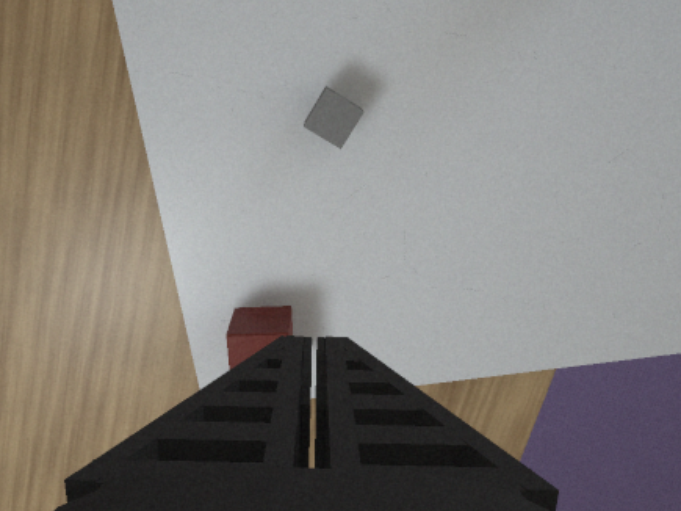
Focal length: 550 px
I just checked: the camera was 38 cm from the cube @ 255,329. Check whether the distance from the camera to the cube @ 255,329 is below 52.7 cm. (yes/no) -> yes
